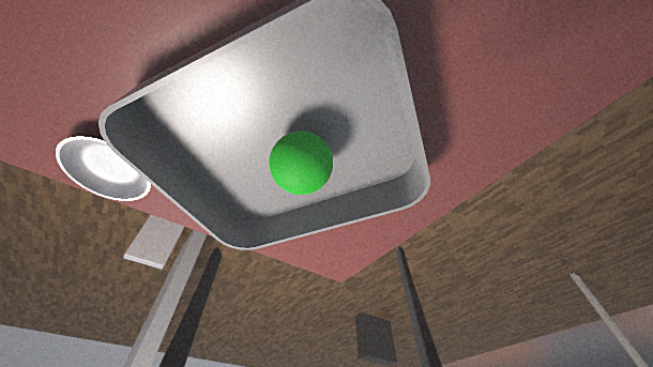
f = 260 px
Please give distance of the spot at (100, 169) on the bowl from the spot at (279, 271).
204.3 cm
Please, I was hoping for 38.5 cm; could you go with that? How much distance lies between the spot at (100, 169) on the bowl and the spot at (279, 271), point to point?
204.3 cm
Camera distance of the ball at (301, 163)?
20.8 cm
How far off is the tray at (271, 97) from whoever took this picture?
22.5 cm
